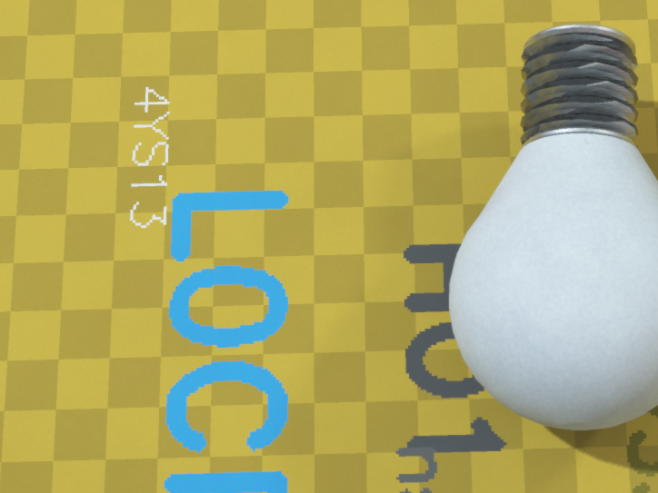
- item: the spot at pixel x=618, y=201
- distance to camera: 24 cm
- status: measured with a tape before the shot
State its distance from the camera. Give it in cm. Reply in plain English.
The depth at the spot at pixel x=618, y=201 is 24 cm.
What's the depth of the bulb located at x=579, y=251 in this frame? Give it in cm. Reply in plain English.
The bulb located at x=579, y=251 is at a depth of 23.4 cm.
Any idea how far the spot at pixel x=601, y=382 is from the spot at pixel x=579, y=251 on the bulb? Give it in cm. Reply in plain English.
Measured in 3D, the distance from the spot at pixel x=579, y=251 on the bulb to the spot at pixel x=601, y=382 is 1.9 cm.
